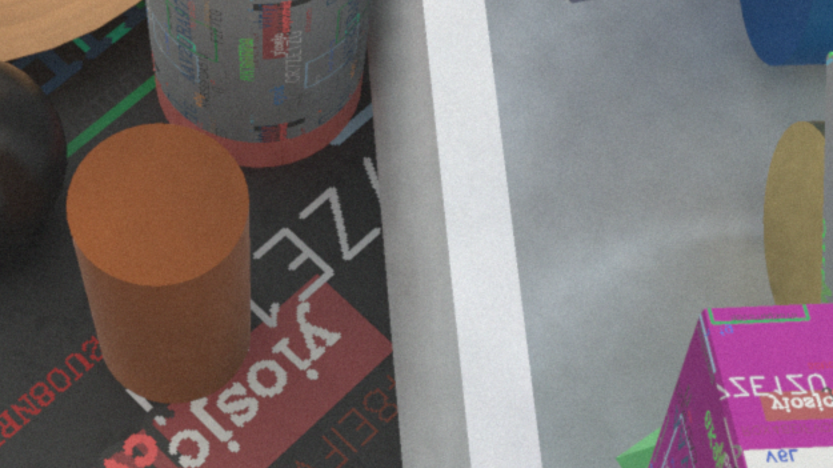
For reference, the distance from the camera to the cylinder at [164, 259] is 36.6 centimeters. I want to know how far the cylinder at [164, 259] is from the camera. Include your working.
Depth = 36.6 cm (as stated)
There's nothing to calculate: the depth is 36.6 cm.
